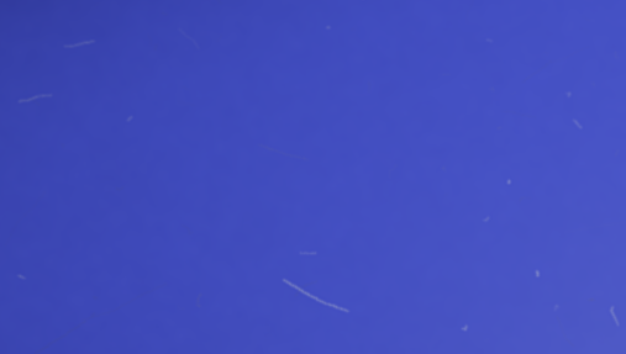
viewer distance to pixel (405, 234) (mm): 413
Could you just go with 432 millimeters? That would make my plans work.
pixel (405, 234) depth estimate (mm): 413
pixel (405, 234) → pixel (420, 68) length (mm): 159
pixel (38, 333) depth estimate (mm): 370
